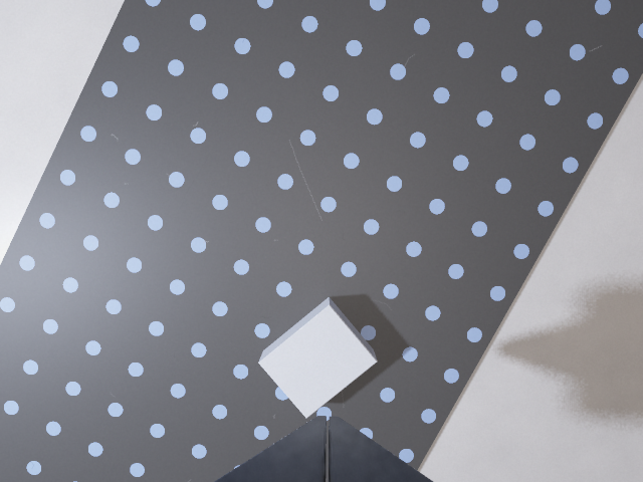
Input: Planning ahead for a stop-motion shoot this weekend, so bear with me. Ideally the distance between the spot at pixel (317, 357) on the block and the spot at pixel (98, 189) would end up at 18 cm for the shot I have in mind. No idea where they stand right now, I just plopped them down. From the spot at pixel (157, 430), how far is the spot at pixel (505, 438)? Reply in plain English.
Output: The 3D distance between the spot at pixel (157, 430) and the spot at pixel (505, 438) comes to 18.3 cm.
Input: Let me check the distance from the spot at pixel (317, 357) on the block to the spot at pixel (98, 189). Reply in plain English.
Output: As the crow flies, the spot at pixel (317, 357) on the block to the spot at pixel (98, 189) is 13.6 cm.
